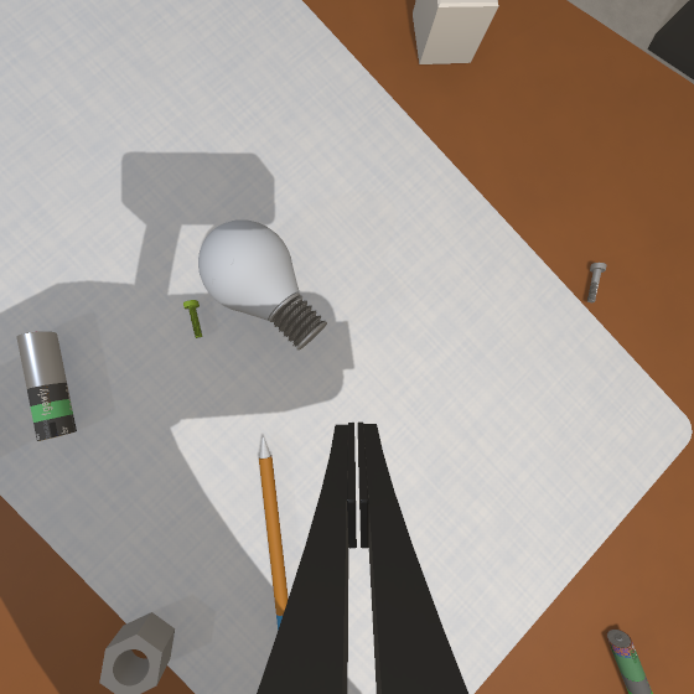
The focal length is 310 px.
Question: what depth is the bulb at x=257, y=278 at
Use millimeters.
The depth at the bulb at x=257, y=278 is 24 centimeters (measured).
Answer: 240 millimeters

